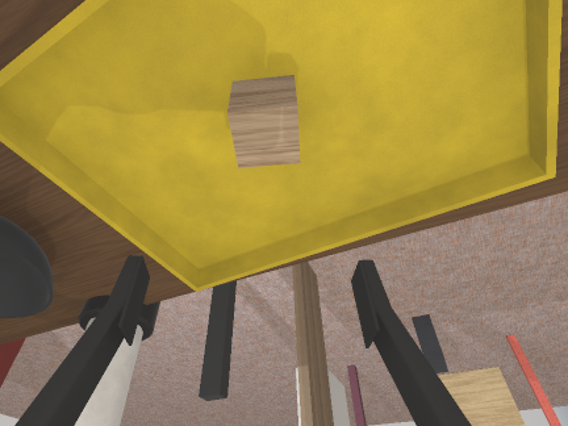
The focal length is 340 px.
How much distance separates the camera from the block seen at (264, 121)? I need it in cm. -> 19.2
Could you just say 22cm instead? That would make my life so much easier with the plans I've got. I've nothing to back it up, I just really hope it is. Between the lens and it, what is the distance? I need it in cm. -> 19.2
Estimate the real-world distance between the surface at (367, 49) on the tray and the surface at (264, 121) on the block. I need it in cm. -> 7.5
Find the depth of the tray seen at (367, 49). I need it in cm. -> 20.4
